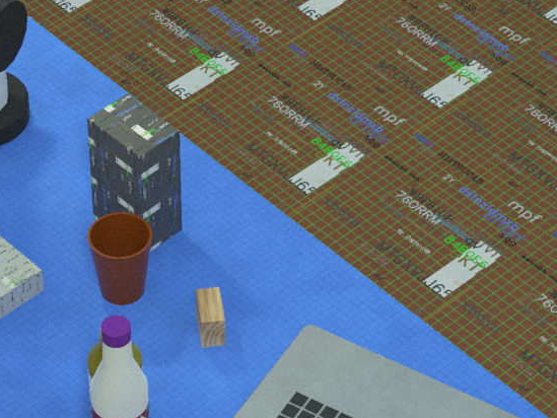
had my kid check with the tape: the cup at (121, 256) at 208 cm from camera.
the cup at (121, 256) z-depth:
208 cm
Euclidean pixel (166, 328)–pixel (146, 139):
17 cm
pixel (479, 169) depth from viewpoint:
304 cm
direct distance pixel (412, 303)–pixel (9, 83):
80 cm
